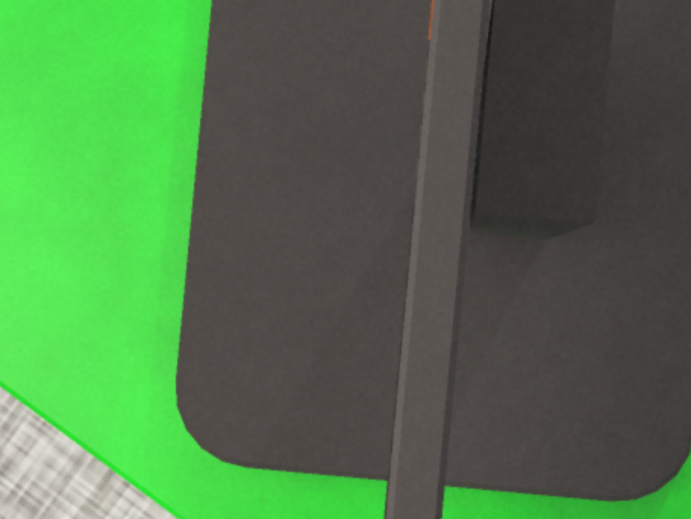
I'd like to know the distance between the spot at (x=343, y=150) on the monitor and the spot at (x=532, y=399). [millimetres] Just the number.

101

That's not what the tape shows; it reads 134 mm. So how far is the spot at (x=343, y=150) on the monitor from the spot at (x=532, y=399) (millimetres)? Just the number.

134

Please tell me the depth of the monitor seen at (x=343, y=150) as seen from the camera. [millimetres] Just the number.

990

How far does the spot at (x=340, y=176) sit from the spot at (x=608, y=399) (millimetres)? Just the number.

149

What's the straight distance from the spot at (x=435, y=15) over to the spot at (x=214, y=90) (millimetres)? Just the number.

561

